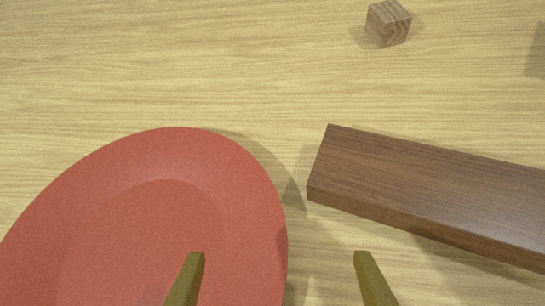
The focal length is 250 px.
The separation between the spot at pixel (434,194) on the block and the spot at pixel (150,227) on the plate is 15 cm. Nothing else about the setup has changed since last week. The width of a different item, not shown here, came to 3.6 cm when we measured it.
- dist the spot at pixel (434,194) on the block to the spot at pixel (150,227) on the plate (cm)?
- I get 15 cm.
